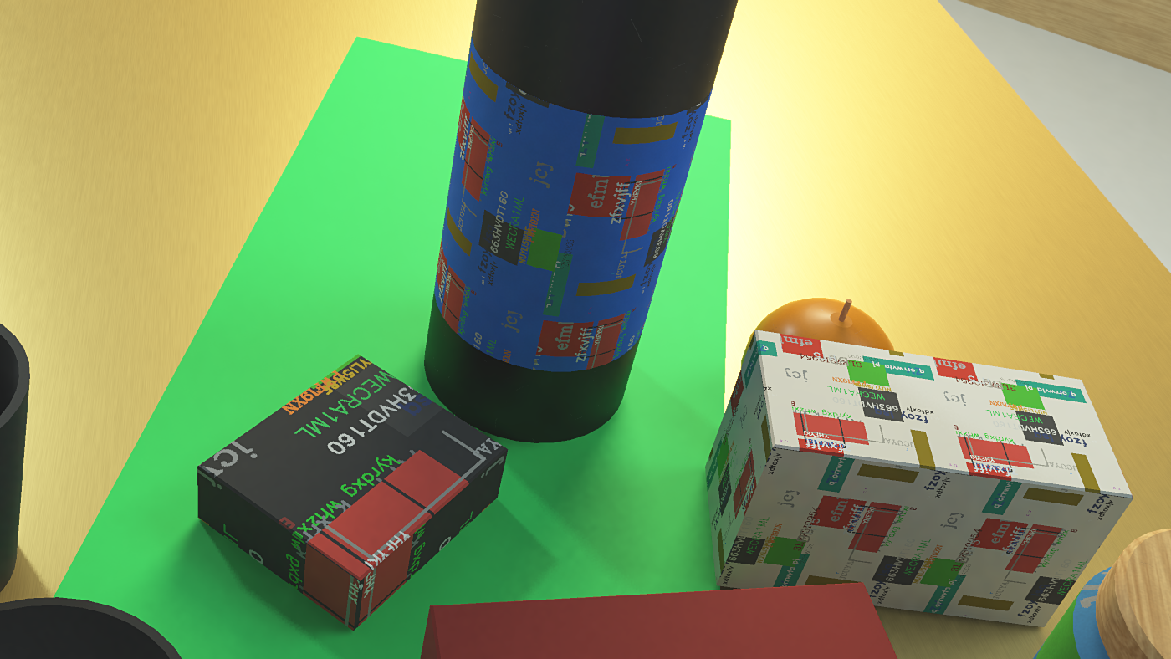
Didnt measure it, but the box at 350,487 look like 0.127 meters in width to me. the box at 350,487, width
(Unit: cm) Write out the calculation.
Depth ≈ 45.7 cm
Endpoints: (265, 419), (441, 548)
Size in the image = √((441 - 265)² + (548 - 419)²) = 218 px
Focal length ≈ 1270 px
True size = depth × size in the image / focal length = 45.7 × 218 / 1270 = 7.8 cm
